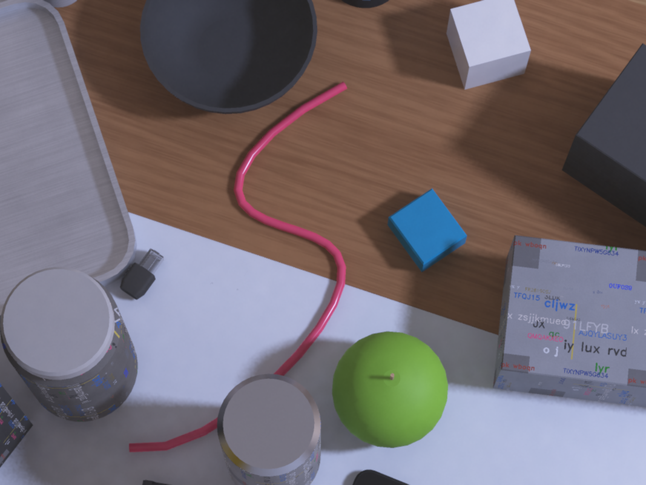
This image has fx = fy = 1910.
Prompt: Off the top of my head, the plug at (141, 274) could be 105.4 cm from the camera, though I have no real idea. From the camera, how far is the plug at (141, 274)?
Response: 134.8 cm

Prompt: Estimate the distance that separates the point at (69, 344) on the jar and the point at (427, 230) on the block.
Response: 28.6 cm

